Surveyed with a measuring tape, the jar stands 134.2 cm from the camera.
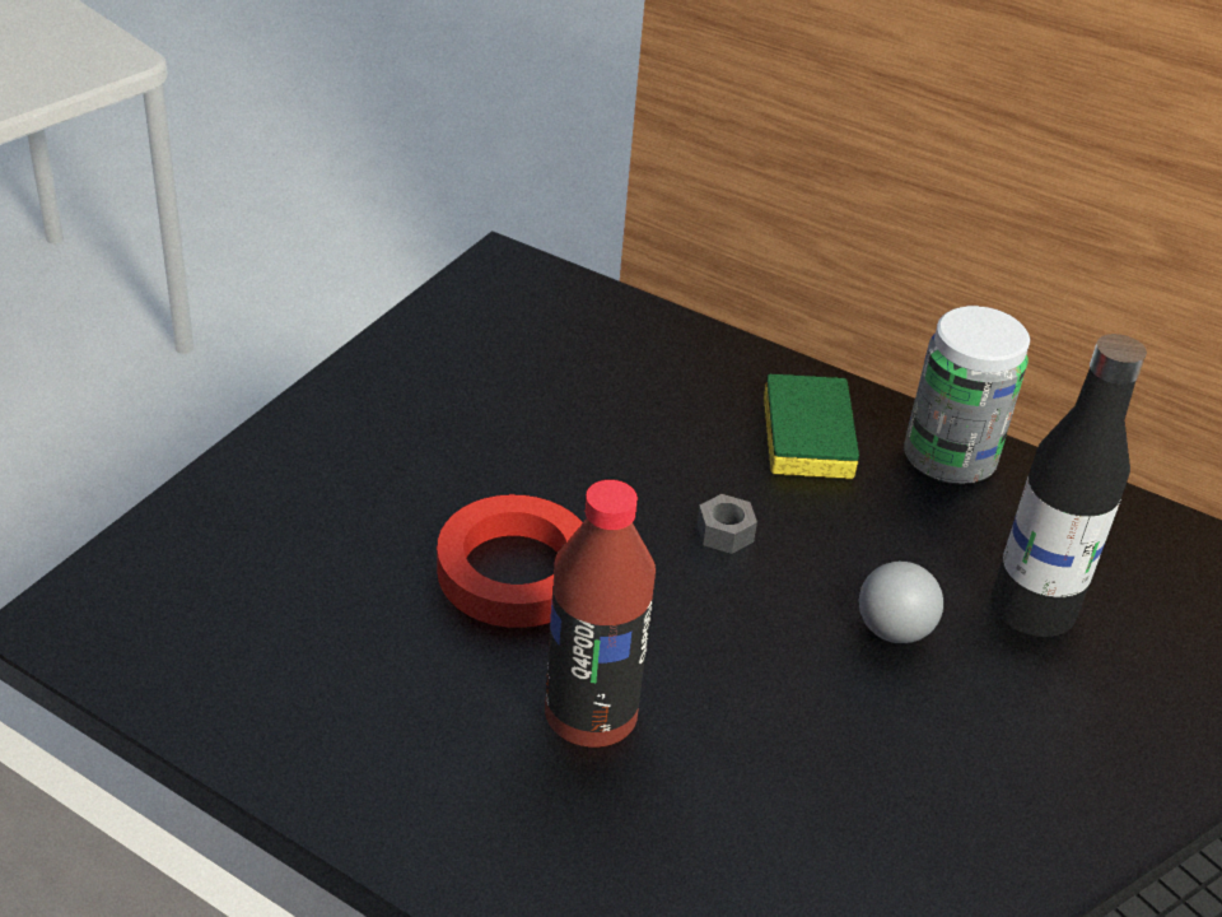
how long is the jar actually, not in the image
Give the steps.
Distance: about 134.2 cm (from the question)
Opposite edges: (941, 481), (990, 308)
Size in the image = sqrt((990 - 941)^2 + (481 - 308)^2) = 180 px
Focal length: about 1640 px
True size = distance * size in the image / focal length = 134.2 * 180 / 1640 = 14.7 cm
